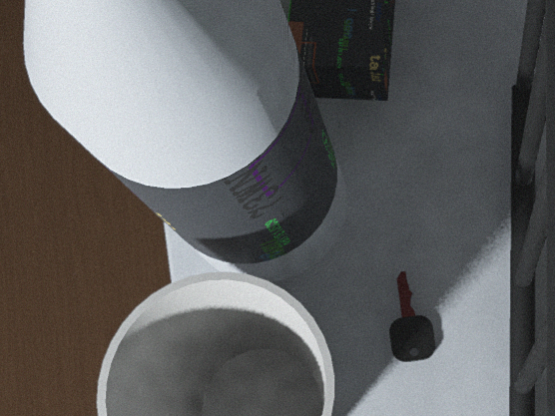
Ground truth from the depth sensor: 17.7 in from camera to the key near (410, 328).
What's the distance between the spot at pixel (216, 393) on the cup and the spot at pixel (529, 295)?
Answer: I get 5.6 in.
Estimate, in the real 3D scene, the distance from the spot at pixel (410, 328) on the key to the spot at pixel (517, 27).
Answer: It comes to 6.1 in.
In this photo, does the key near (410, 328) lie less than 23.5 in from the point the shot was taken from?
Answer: yes
